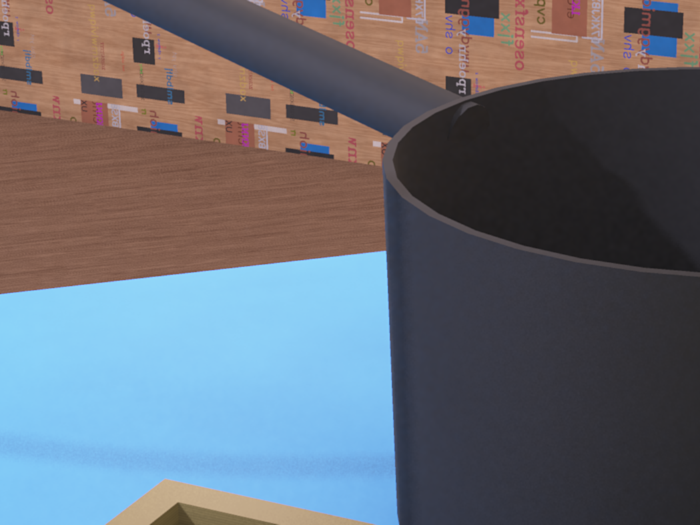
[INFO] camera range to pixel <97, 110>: 358.3 centimetres
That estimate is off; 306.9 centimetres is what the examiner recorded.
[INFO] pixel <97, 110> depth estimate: 306.9 centimetres
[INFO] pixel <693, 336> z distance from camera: 44.7 centimetres
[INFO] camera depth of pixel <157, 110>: 301.7 centimetres
